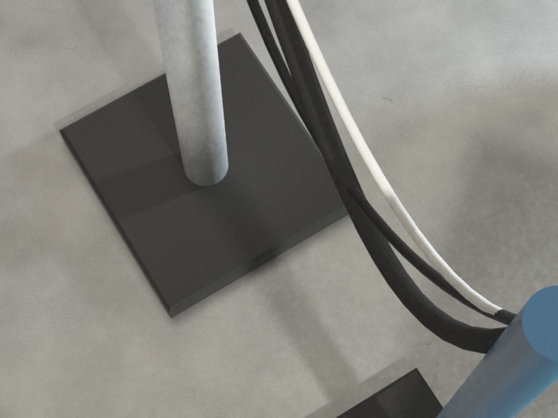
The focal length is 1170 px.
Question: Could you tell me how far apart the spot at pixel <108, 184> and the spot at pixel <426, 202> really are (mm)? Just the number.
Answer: 174

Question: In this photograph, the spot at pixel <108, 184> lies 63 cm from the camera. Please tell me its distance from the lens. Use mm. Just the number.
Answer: 630

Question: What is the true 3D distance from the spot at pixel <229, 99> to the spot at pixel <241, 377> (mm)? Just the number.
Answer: 154

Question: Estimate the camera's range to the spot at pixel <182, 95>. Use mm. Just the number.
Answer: 525

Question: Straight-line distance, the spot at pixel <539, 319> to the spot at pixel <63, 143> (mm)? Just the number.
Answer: 425

